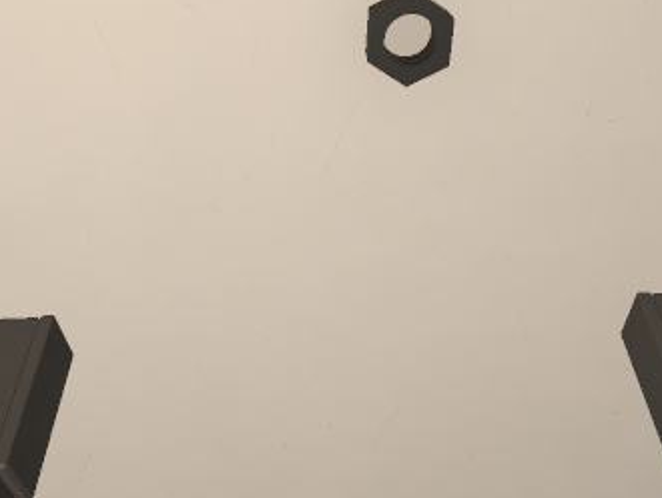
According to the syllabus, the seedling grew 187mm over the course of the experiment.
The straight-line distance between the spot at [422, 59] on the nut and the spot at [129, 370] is 253mm.
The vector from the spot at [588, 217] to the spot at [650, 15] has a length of 111mm.
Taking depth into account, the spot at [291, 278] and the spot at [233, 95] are 110mm apart.
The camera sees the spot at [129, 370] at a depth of 439mm.
